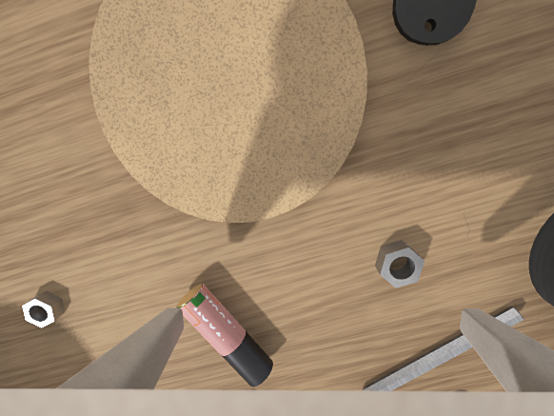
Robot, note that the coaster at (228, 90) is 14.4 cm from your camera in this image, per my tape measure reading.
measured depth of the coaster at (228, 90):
14.4 cm
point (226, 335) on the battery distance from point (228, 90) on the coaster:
12.7 cm
